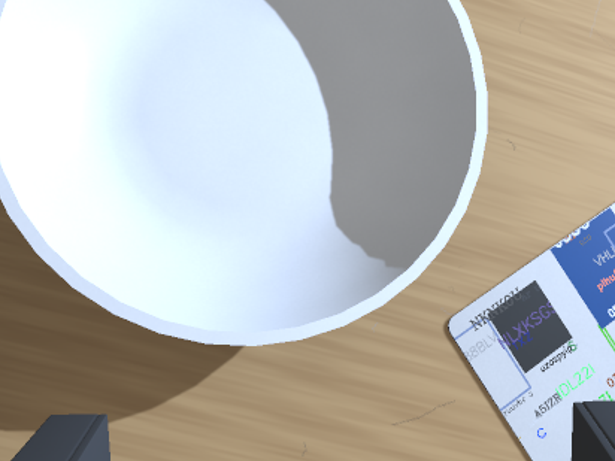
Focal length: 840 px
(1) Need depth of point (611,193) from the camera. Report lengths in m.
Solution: 0.24
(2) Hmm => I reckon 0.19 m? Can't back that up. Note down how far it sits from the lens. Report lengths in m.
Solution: 0.24
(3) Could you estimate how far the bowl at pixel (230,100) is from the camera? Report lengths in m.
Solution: 0.221
